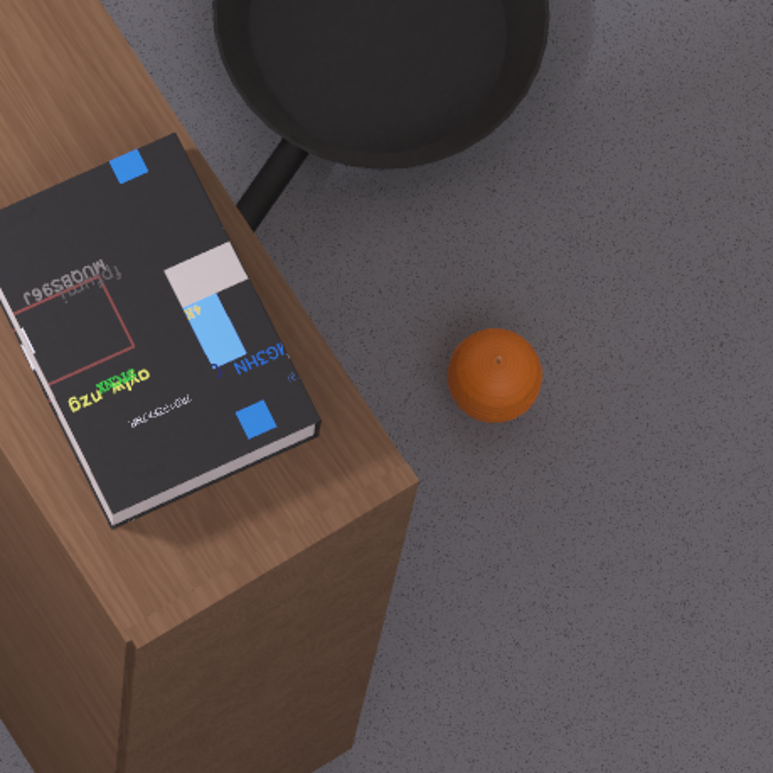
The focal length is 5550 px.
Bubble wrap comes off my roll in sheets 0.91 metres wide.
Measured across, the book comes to 0.14 metres.
